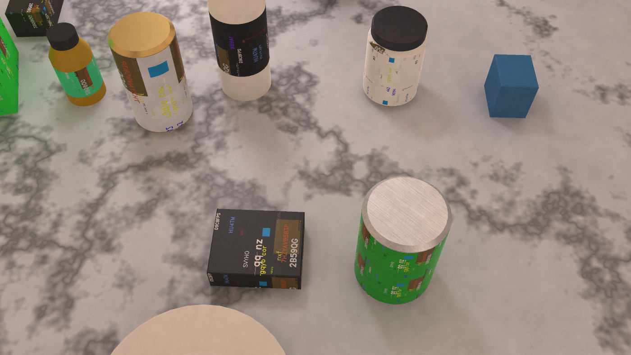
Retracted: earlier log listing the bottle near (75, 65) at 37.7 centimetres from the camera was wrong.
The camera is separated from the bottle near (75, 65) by 65.1 centimetres.
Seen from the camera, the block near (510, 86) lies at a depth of 65.3 centimetres.
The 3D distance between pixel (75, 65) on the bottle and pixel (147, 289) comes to 26.2 centimetres.
